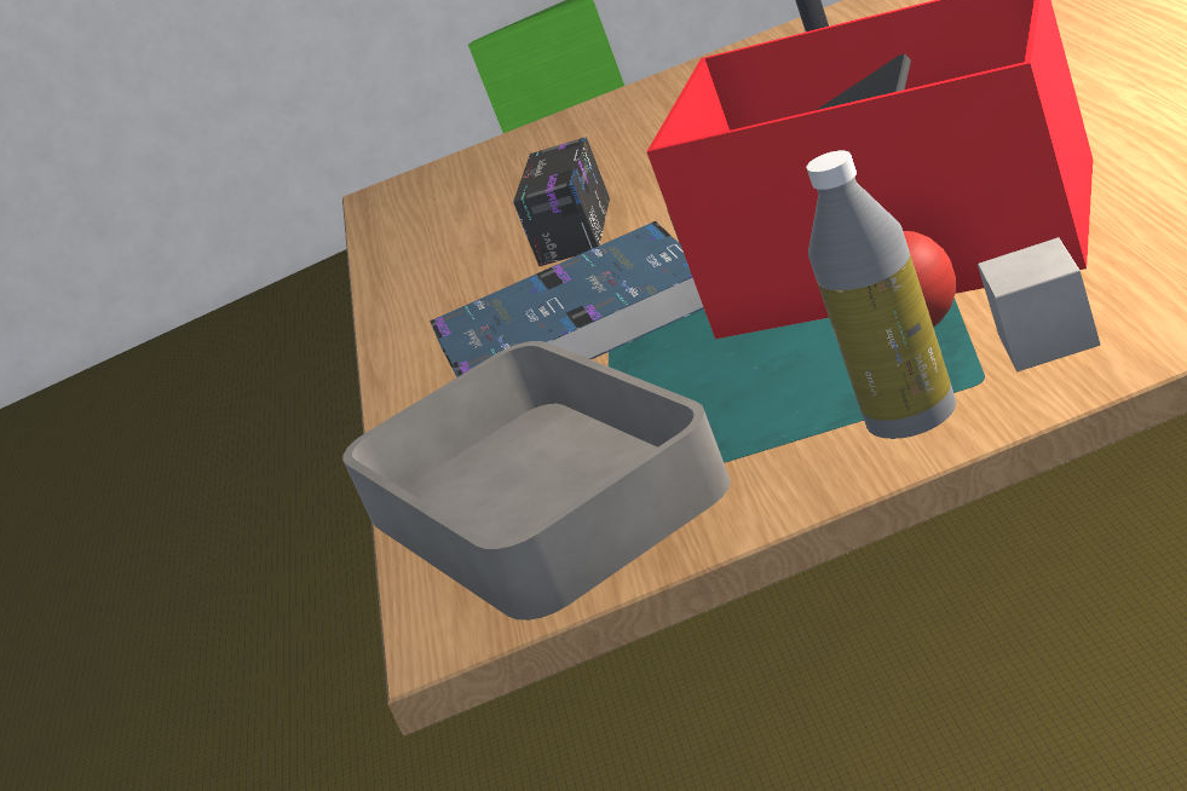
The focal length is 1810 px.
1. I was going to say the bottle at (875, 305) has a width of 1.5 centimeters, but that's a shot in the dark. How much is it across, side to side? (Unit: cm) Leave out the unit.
6.3
